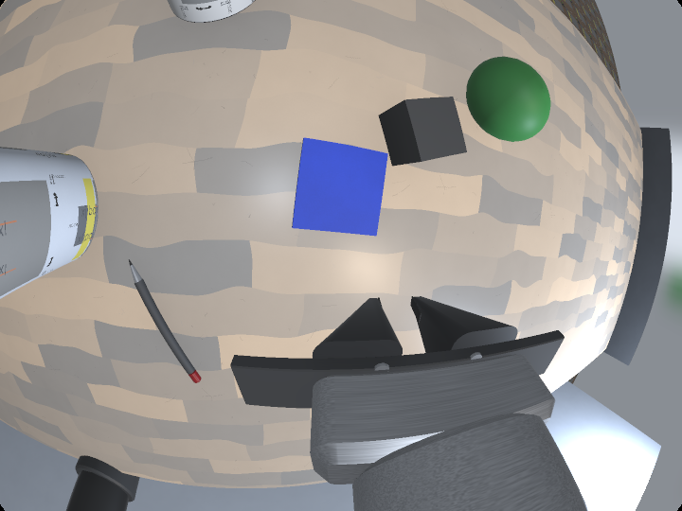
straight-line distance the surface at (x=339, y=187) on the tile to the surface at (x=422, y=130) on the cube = 6 centimeters
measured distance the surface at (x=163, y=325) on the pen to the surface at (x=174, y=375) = 5 centimeters
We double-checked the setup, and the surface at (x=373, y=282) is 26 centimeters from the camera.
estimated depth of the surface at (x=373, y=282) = 26 centimeters
